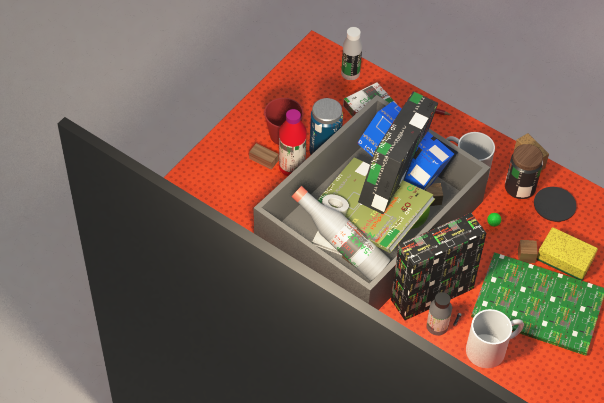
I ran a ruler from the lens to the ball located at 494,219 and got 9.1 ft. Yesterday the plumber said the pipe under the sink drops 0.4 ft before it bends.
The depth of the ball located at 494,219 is 9.1 ft.
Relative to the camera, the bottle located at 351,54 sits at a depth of 9.7 ft.
